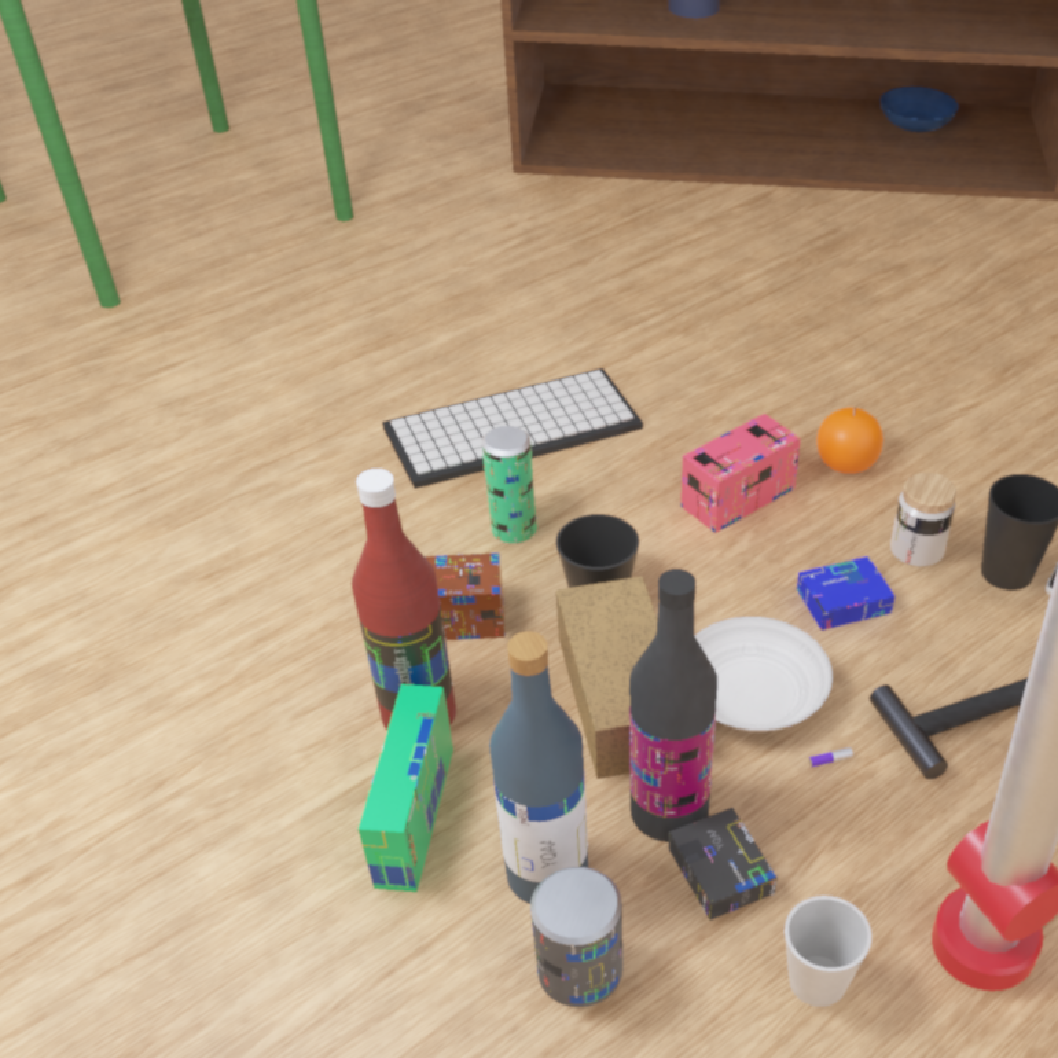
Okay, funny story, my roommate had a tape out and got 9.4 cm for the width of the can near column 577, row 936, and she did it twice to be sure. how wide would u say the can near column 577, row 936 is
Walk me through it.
Physical size ≈ 9.4 cm (your figure)
Answer: 9.4 cm
